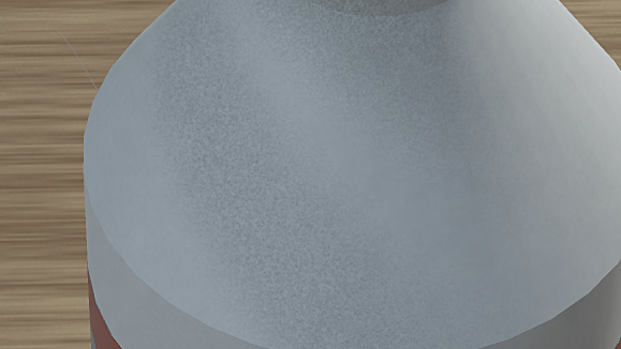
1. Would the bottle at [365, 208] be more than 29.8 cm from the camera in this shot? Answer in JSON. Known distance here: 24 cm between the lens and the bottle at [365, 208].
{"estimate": false}
